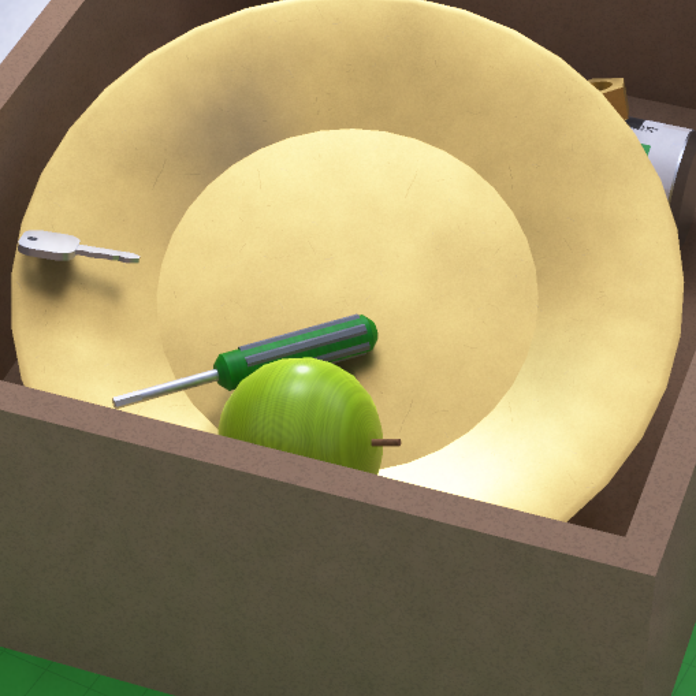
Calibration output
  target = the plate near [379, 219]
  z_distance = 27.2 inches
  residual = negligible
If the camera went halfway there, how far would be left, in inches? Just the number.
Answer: 13.6
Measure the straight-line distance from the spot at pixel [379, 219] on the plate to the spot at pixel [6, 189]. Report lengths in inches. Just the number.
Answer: 4.1
